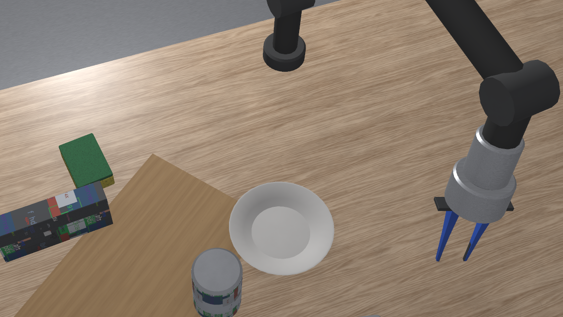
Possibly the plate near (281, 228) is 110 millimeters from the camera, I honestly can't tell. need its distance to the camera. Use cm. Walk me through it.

Real span ~ 17.0 cm
Edges: (229, 228), (333, 228)
Span in the image = 333 - 229 = 104 px
Focal length ~ 720 px
Depth = focal length * real span / span in the image = 720 * 17.0 / 104 = 117.7 cm
